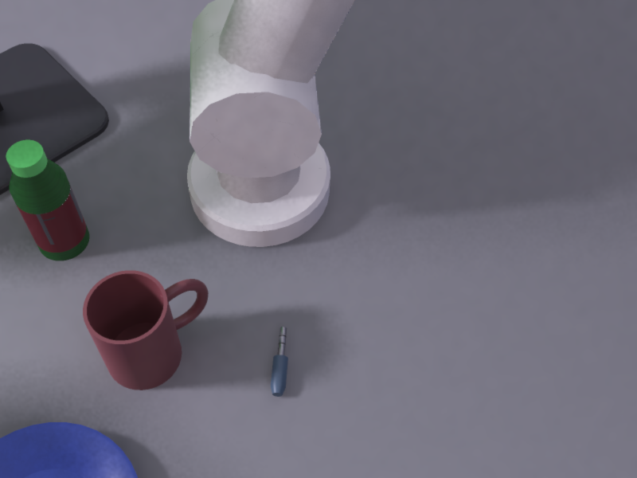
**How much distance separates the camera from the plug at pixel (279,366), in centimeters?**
roughly 67.6cm

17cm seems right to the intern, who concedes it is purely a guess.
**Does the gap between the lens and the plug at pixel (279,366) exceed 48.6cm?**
yes

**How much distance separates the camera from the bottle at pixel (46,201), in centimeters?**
roughly 67cm

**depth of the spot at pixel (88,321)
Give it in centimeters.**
roughly 61.3cm

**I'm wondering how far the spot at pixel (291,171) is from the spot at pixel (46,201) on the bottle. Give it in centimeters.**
roughly 22cm

